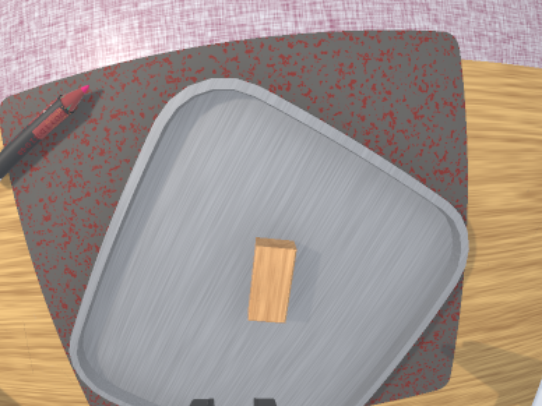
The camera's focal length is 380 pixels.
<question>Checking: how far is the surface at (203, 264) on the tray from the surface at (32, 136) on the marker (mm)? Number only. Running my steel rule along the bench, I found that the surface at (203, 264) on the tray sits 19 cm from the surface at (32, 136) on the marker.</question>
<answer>190</answer>
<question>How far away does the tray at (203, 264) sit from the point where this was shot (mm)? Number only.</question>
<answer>326</answer>
